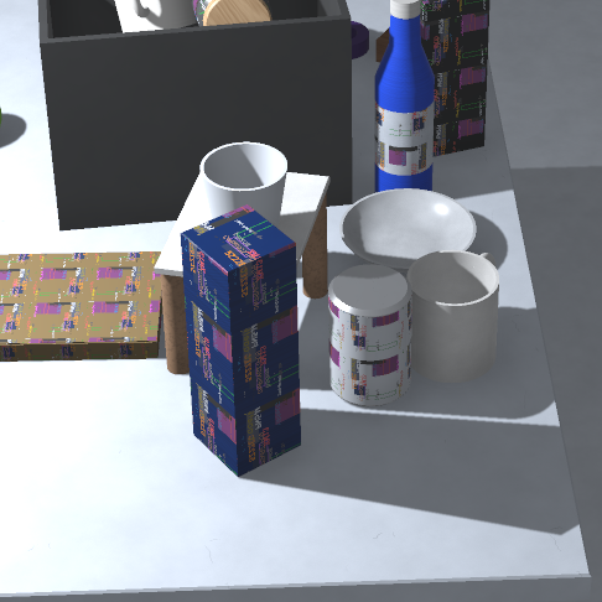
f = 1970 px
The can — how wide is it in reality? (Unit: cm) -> Roughly 7 cm.
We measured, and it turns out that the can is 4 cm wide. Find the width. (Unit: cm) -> I'll go with the given 4 cm.
